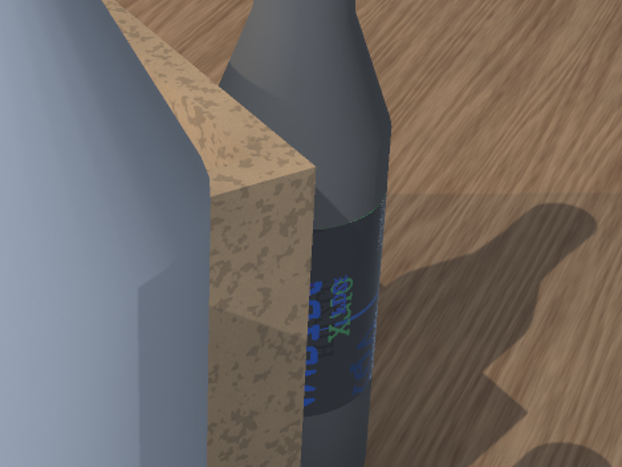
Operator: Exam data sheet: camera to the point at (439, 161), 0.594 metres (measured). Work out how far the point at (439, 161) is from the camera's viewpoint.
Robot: 0.594 metres
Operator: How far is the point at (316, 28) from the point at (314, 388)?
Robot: 0.099 metres
